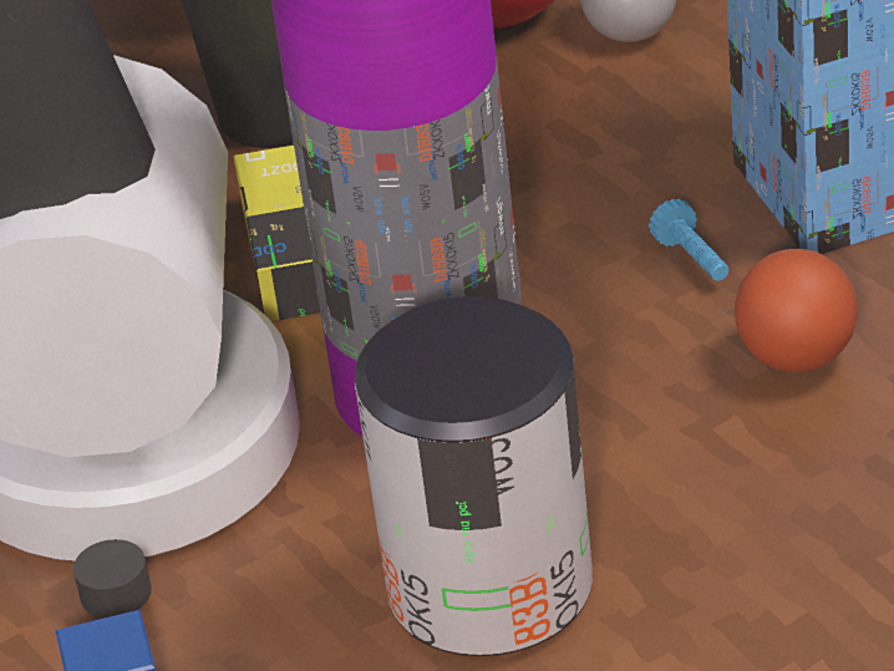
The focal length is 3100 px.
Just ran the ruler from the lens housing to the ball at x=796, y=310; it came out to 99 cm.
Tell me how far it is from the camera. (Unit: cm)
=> 99
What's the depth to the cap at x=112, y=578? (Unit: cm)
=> 94
